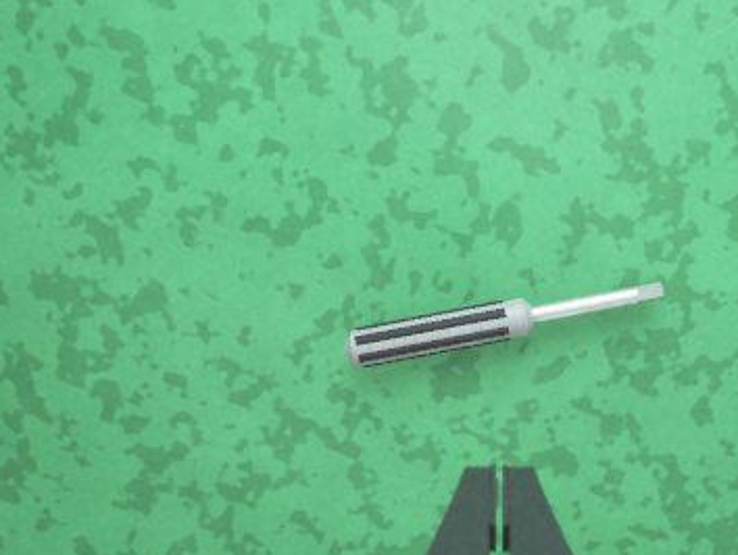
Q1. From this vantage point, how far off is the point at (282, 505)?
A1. 26.9 centimeters

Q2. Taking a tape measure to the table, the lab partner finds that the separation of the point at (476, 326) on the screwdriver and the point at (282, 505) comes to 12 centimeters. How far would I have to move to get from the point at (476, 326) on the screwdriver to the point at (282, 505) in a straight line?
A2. 12 centimeters

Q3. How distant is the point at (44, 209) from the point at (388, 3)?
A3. 15.5 centimeters

